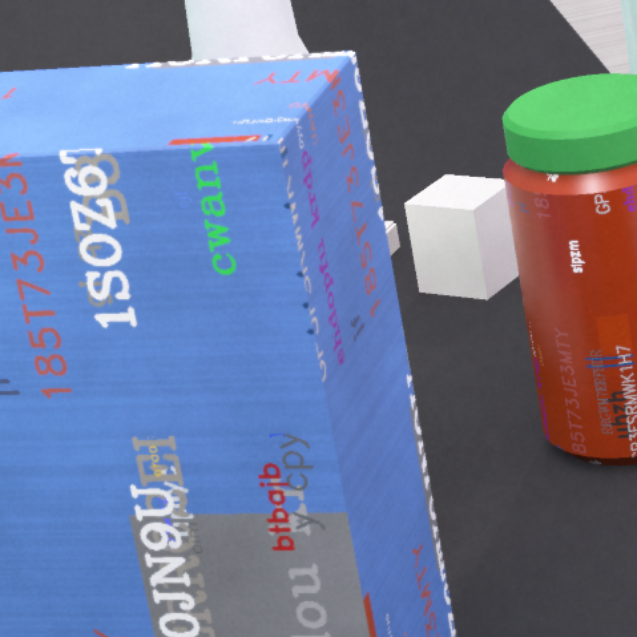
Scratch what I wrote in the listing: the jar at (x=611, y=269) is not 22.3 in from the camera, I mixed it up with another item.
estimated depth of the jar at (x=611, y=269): 37.8 in
